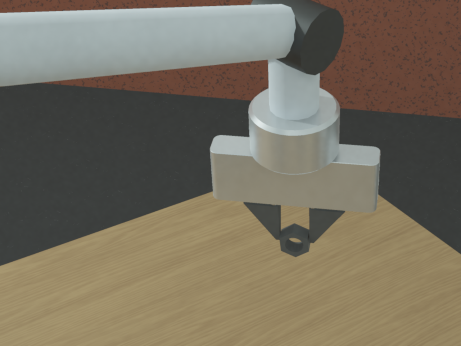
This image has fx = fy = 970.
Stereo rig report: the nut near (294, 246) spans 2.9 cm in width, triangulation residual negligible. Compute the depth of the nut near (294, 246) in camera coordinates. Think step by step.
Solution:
True size ~ 2.9 cm, as given
Edges: (279, 241), (309, 238)
Apparent size = sqrt((309 - 279)**2 + (241 - 238)**2) = 30 px
Depth = focal length * true size / apparent size = 970 * 2.9 / 30 = 93.8 cm
